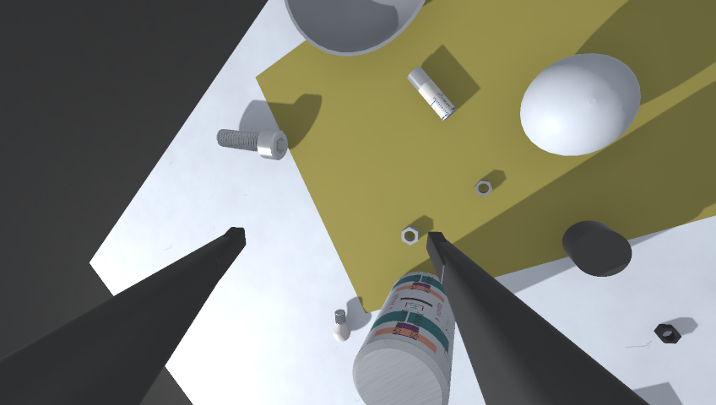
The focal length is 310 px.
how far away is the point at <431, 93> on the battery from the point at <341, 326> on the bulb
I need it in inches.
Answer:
10 in
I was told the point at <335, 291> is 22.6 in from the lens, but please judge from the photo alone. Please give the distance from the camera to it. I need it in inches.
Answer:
13.9 in
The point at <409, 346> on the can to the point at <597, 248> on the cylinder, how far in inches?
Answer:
6.4 in
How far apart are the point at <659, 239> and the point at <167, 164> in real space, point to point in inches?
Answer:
20.2 in
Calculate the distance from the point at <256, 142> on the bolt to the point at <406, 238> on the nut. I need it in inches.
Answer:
7.2 in
